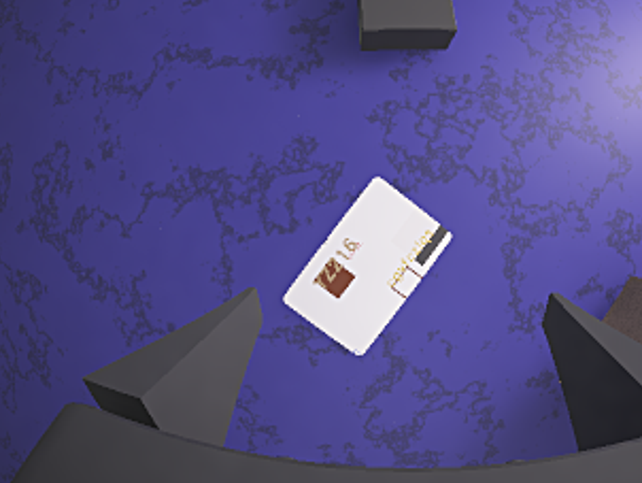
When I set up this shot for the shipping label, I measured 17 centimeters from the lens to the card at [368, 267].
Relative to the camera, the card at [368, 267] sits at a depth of 17 centimeters.
